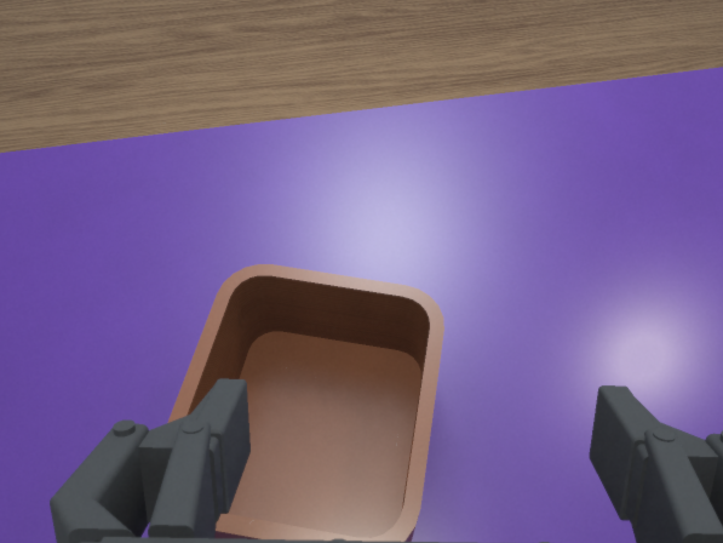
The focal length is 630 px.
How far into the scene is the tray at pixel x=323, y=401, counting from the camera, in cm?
24 centimeters or so.
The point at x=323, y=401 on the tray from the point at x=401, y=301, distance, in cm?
That's roughly 5 centimeters.
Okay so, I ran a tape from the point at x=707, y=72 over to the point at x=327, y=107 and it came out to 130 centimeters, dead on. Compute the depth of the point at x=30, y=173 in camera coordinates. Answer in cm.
Depth: 33 centimeters.
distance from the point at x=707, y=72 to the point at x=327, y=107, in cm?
I get 130 centimeters.
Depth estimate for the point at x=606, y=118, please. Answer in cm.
The depth is 35 centimeters.
